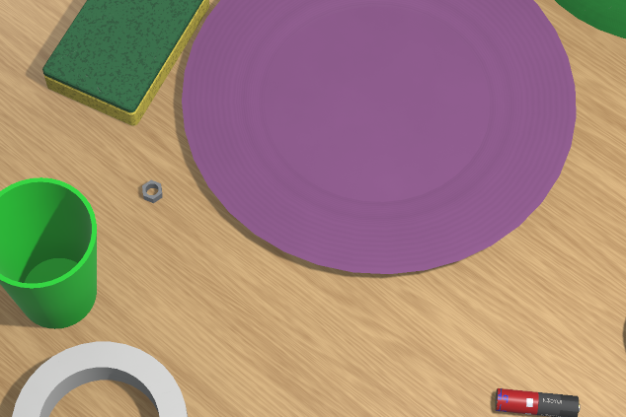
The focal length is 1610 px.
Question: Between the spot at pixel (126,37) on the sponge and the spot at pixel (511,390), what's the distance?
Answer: roughly 357 millimeters

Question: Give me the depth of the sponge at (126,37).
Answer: roughly 1115 millimeters

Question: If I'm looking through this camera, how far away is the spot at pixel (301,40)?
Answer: roughly 1139 millimeters

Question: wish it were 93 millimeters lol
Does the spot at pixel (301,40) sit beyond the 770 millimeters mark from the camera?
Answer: yes

